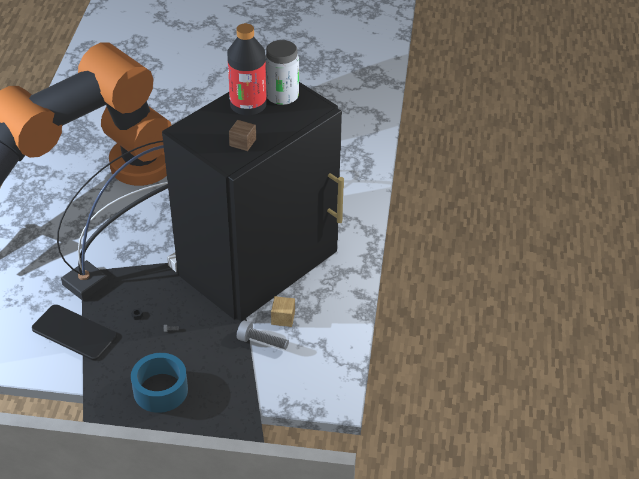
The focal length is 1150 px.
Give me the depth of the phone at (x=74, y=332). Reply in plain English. Its depth is about 2.19 meters.
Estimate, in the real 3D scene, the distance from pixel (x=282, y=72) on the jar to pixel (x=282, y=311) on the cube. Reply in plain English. roughly 0.46 meters
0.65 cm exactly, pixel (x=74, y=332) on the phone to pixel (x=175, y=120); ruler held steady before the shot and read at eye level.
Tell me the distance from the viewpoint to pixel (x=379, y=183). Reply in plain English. Looks like 2.5 meters.
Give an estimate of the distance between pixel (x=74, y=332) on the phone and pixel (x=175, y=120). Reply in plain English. 0.65 cm can't be right. It looks like about 0.65 meters.
